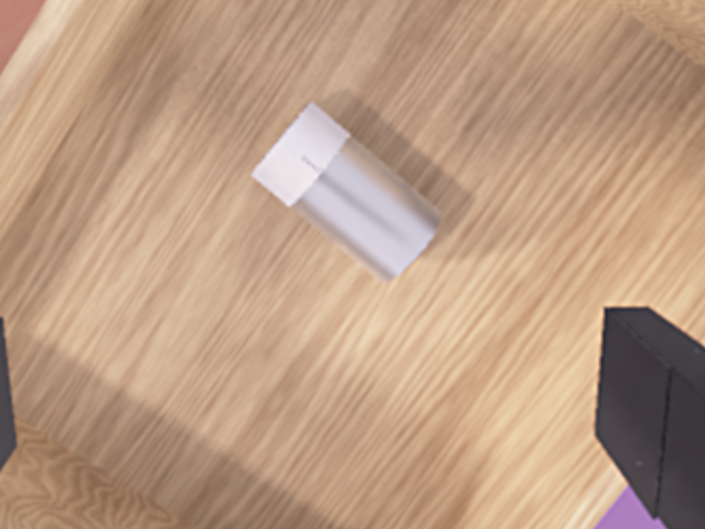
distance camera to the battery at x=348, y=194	27.3 centimeters.
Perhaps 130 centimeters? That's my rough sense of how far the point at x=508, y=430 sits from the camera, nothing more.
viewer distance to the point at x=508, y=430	32.9 centimeters.
